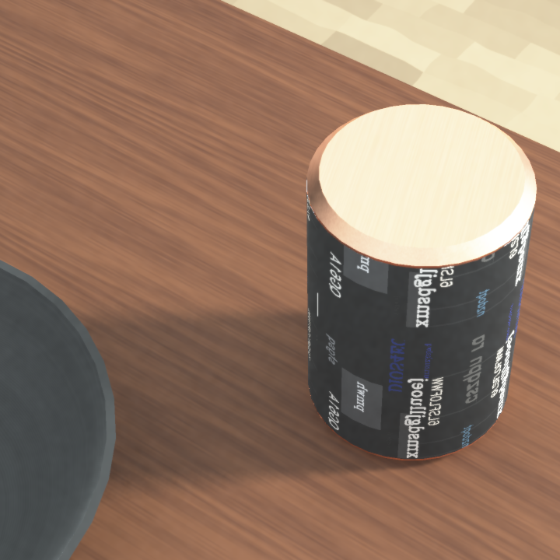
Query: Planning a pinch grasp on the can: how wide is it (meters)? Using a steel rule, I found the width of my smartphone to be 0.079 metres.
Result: approximately 0.071 metres
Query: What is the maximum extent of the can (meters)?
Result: approximately 0.126 metres
